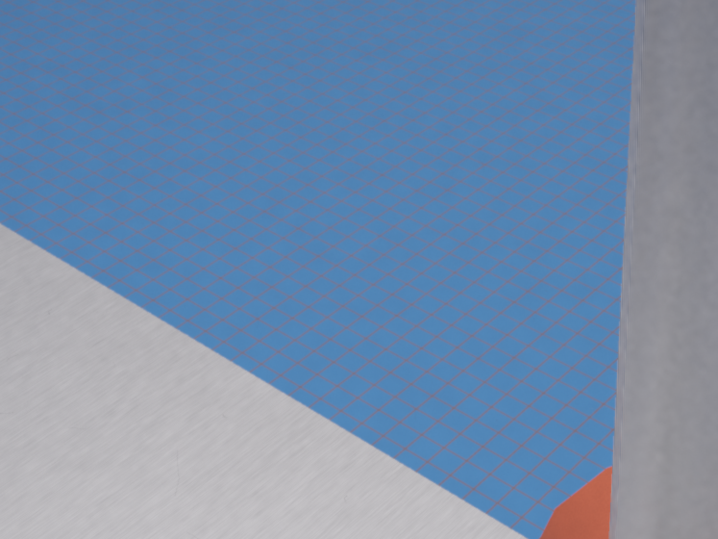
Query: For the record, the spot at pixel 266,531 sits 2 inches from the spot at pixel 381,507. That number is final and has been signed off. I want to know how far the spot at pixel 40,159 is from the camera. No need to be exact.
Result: The depth is 91 inches.
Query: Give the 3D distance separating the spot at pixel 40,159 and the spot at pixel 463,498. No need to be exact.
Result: Straight line: 38 inches.
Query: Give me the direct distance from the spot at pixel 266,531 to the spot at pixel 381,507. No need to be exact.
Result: 2 inches
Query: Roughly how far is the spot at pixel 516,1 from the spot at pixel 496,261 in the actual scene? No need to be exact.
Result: It comes to 35 inches.
